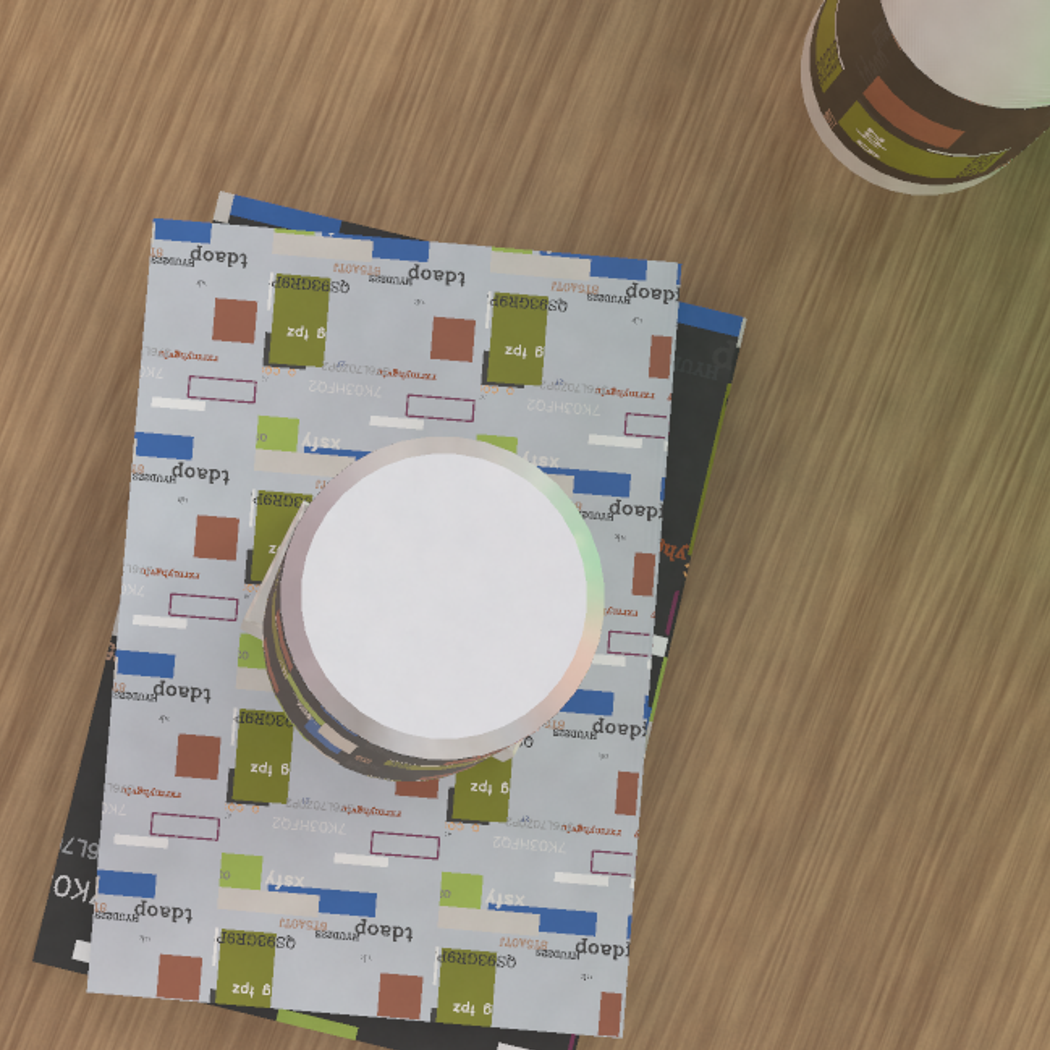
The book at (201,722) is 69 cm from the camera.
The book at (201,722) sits 69 cm from the camera.
